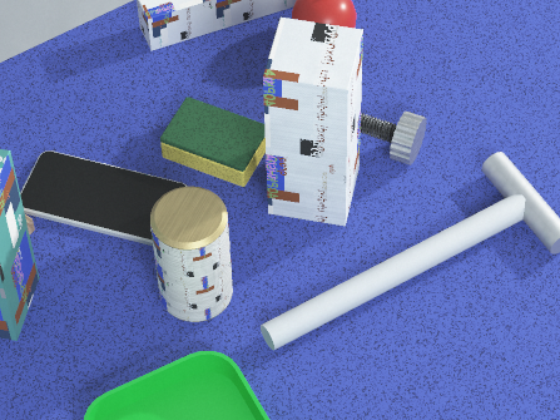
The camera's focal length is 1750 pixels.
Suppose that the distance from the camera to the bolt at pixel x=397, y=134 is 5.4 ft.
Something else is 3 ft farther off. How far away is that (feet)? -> 8.4 ft
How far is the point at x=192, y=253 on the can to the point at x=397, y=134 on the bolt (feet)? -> 0.9 ft
